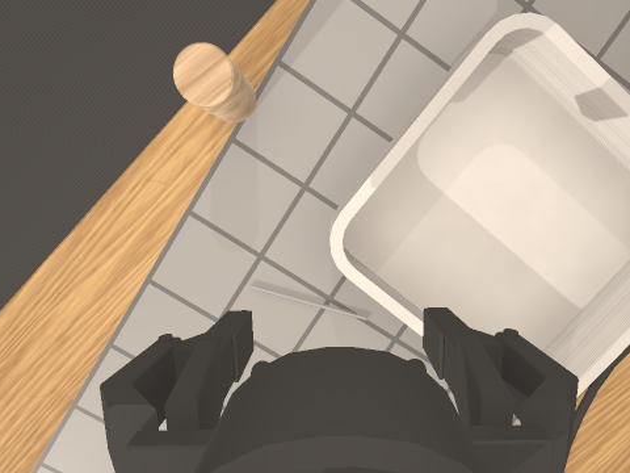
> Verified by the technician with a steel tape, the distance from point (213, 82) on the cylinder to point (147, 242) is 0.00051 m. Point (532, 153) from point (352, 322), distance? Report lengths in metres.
Around 0.165 m, point to point.
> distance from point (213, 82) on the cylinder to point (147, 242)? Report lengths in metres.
It looks closer to 0.124 m, so I'd double-check that 0.00051 m.
